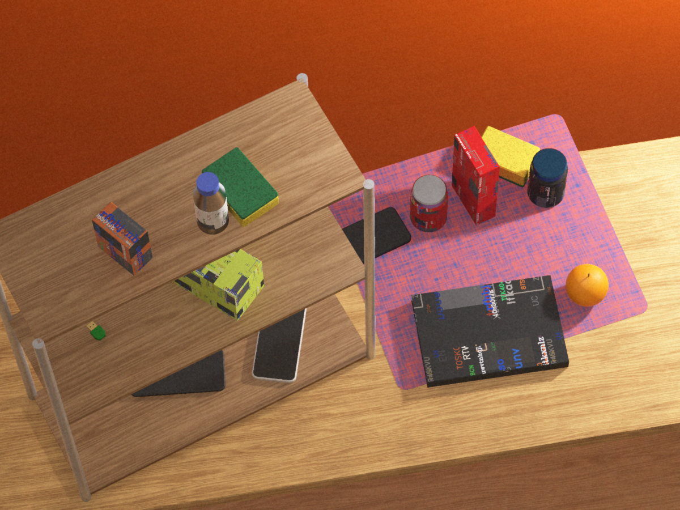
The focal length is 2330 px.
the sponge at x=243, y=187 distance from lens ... 3.2 meters
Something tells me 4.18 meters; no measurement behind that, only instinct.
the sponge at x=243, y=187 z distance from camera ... 3.2 meters
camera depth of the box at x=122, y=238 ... 3.11 meters
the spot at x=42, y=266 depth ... 3.19 meters
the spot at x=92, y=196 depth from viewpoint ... 3.23 meters
